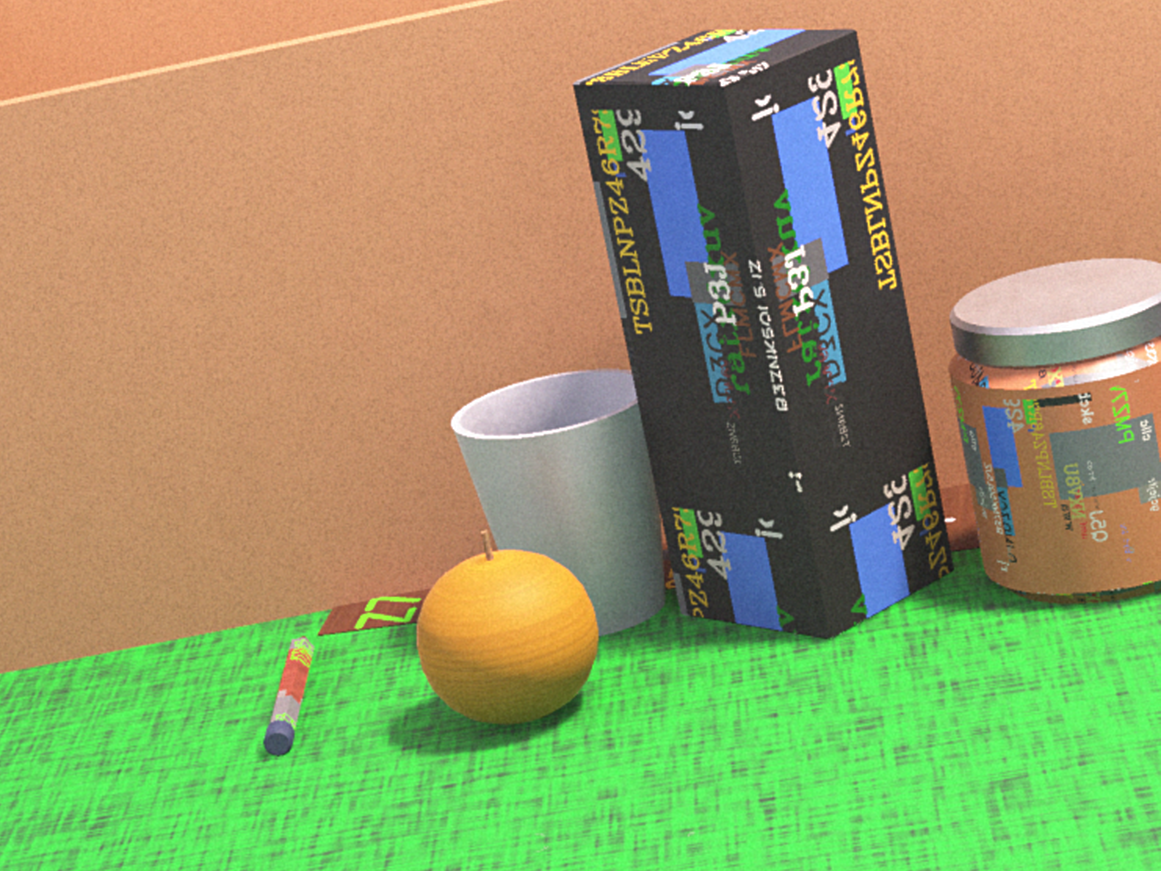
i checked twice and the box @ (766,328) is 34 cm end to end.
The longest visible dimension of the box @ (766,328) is 34 cm.
